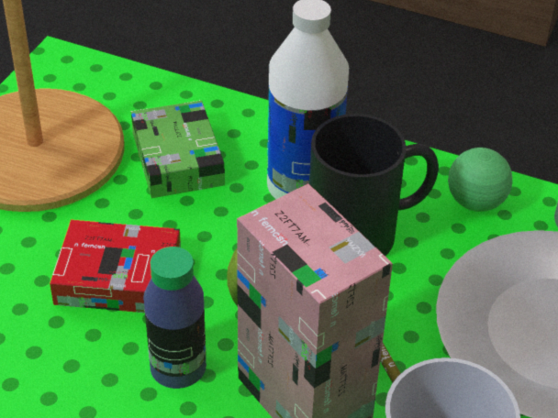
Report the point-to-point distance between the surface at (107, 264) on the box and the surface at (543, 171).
1.215 m
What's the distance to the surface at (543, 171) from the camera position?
2.008 m
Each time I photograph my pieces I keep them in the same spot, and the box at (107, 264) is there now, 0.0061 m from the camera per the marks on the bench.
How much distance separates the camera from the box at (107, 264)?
0.0061 m can't be right. It looks like about 0.954 m.
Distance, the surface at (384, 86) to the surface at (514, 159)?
0.29 m
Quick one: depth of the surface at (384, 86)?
2.164 m
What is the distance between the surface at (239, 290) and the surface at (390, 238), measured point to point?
0.204 m
